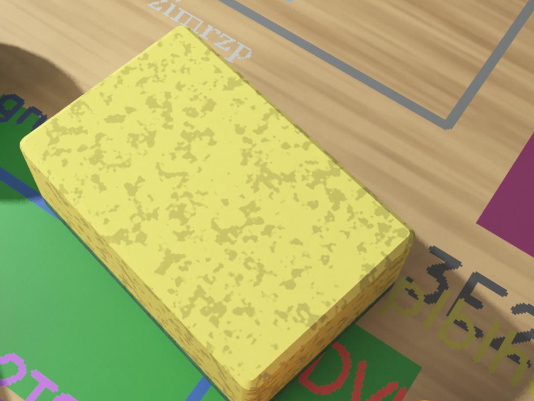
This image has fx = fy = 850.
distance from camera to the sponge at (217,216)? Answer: Around 24 cm
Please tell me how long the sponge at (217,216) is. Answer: Around 10.6 cm
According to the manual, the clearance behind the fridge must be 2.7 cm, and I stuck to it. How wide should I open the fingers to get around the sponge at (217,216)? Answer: Around 7.3 cm
